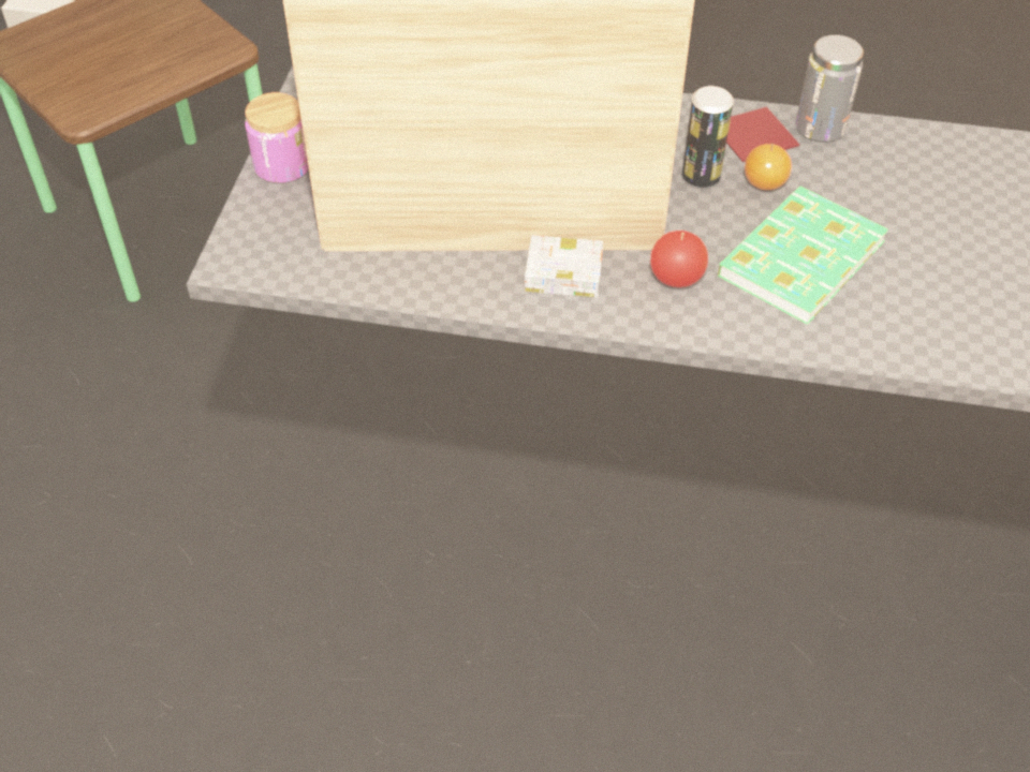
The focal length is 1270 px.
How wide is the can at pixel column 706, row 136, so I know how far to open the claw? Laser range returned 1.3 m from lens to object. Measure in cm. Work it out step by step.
Distance ≈ 130.0 cm, as given
Edge pixels: (686, 134), (727, 140)
Apparent size = √((727 − 686)² + (140 − 134)²) = 41 px
Physical size = distance × apparent size / focal length = 130.0 × 41 / 1270 = 4.2 cm
